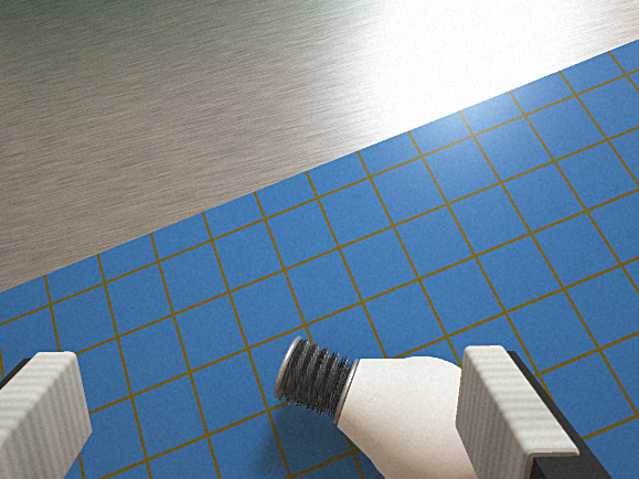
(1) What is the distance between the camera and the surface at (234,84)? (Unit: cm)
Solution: 24.9 centimeters
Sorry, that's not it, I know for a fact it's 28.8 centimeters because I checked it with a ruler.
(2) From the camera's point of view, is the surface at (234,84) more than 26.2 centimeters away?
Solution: yes
